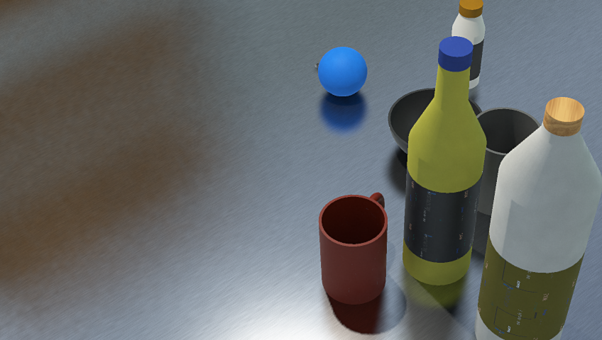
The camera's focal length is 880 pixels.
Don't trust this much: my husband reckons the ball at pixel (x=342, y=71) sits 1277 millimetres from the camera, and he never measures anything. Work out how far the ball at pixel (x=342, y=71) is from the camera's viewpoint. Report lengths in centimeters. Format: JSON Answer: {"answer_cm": 115.6}
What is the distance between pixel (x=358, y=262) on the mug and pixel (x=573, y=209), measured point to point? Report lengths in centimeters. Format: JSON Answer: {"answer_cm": 25.2}
